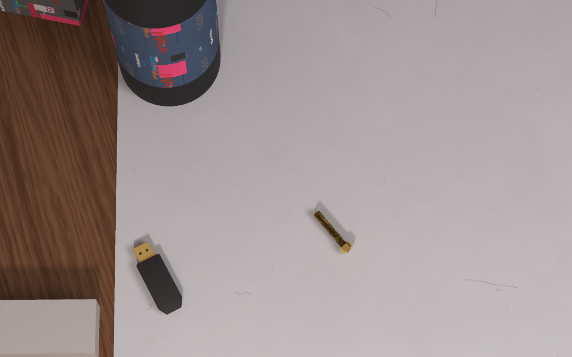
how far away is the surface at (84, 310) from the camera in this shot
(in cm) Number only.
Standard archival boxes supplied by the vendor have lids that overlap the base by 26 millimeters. 111.7
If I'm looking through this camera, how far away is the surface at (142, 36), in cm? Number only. 106.1
